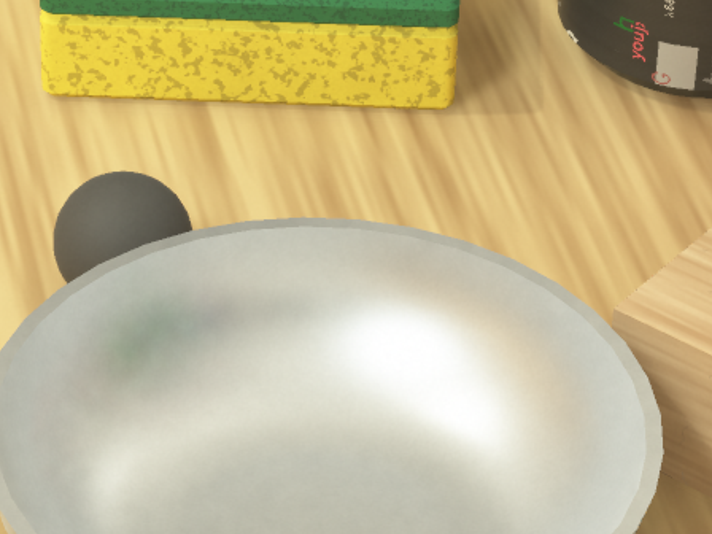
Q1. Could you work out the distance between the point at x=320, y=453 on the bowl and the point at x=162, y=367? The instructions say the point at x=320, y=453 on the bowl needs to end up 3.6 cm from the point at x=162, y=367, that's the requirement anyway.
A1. ~3.4 cm

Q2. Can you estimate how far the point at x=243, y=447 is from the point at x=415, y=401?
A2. ~3.4 cm

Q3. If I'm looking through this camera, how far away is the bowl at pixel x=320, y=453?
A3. ~65.9 cm

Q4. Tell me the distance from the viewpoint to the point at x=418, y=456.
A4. ~65.9 cm

